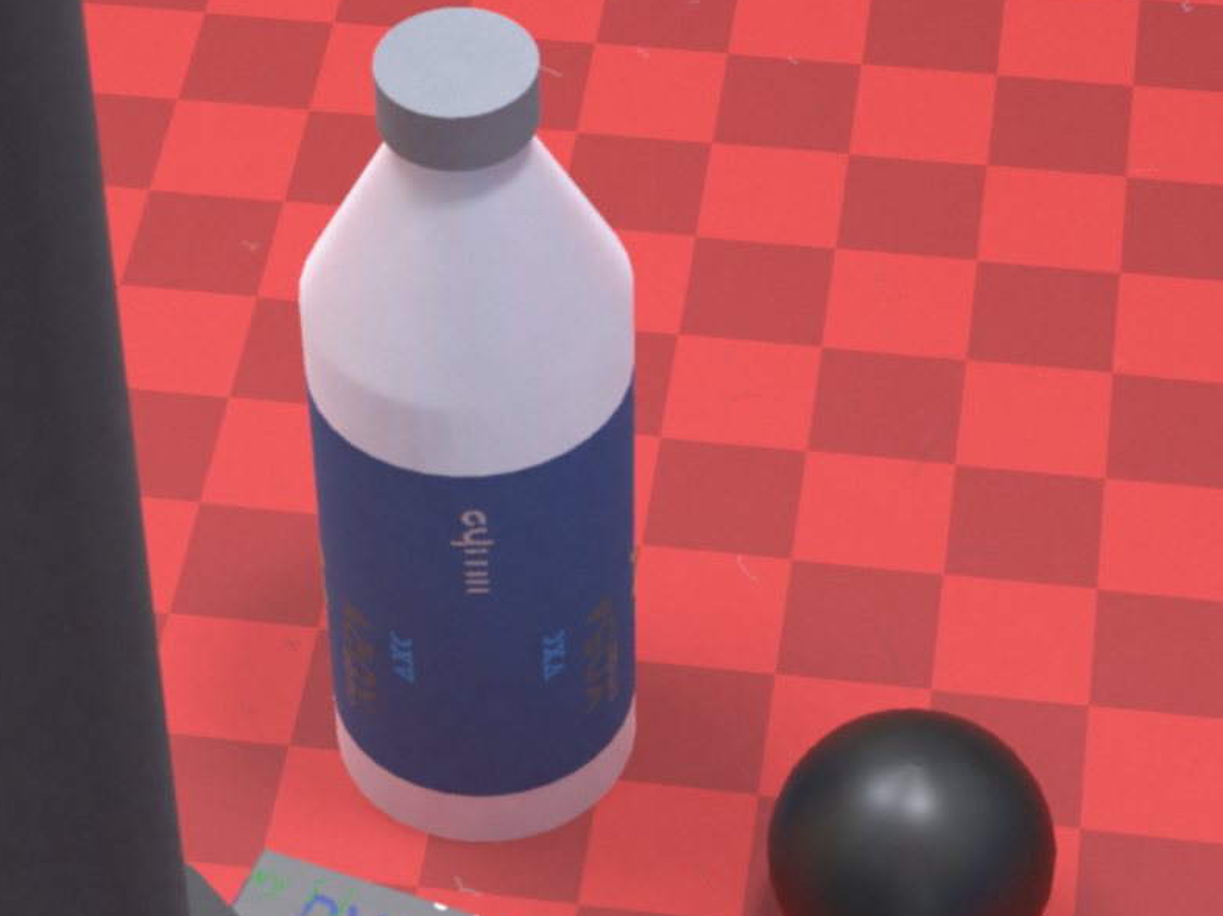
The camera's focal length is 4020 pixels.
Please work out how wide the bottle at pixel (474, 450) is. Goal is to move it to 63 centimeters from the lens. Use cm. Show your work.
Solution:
Distance from the camera: about 77.2 cm
Edges: (310, 425), (632, 423)
Size in the image = sqrt((632 - 310)^2 + (425 - 423)^2) = 322 px
Real size = distance from the camera * size in the image / focal length = 77.2 * 322 / 4020 = 6.2 cm
